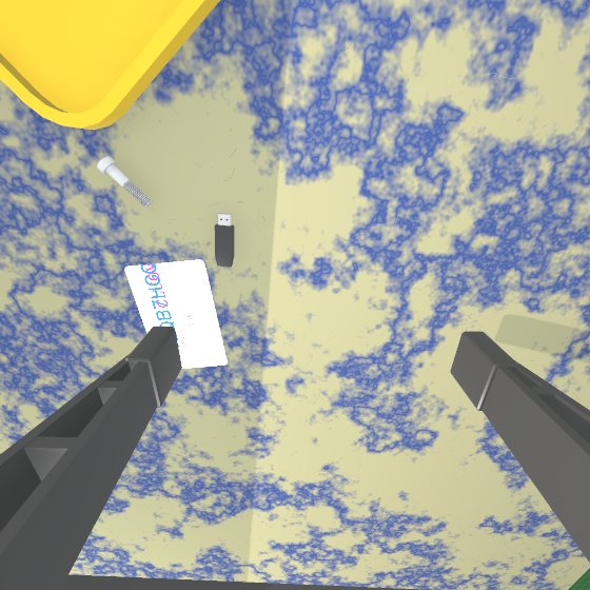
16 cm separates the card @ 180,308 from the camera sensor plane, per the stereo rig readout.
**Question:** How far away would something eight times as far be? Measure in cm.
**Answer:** 128 cm

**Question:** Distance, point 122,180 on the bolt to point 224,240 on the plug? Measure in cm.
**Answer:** approx. 5 cm

